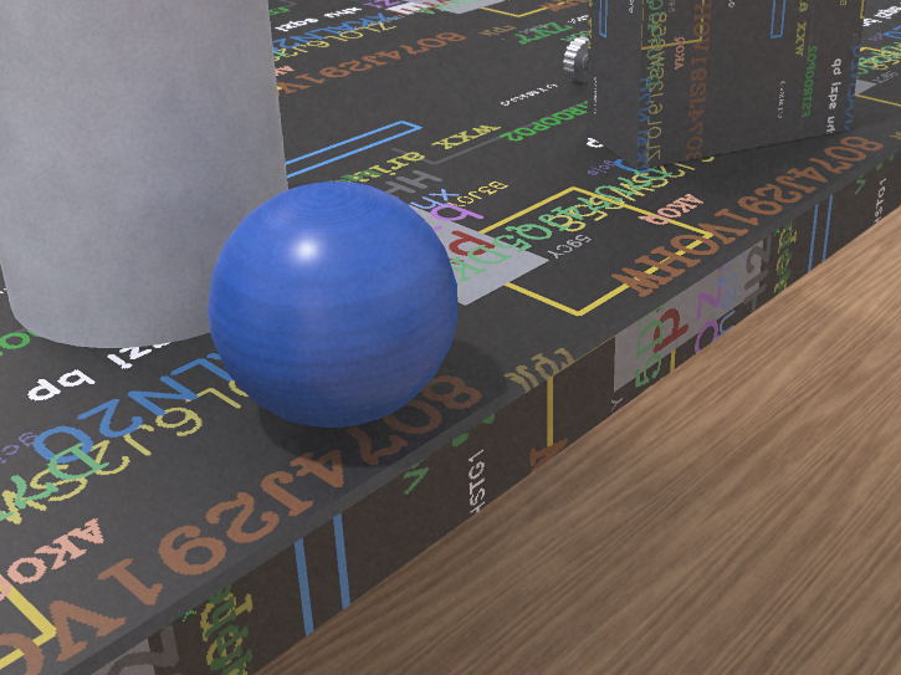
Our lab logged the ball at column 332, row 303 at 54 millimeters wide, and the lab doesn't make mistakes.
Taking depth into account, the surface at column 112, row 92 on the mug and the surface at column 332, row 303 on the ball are 84 millimeters apart.
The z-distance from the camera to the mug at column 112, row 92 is 272 millimeters.
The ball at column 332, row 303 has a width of 54 millimeters.
